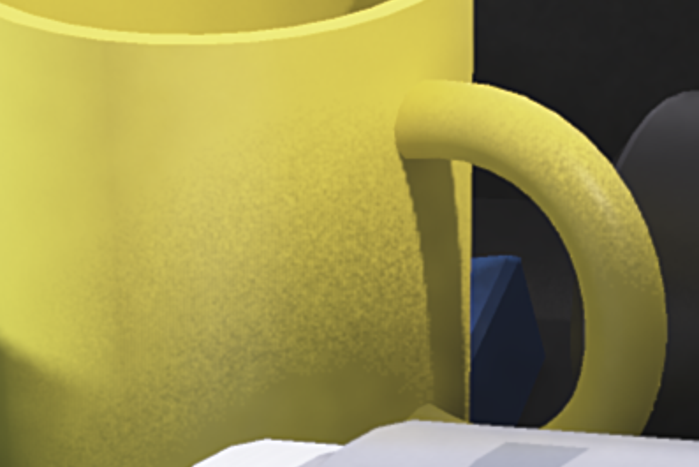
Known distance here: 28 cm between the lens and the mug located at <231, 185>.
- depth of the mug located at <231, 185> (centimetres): 28
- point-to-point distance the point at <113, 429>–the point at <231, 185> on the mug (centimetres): 3
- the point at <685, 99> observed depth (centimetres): 32
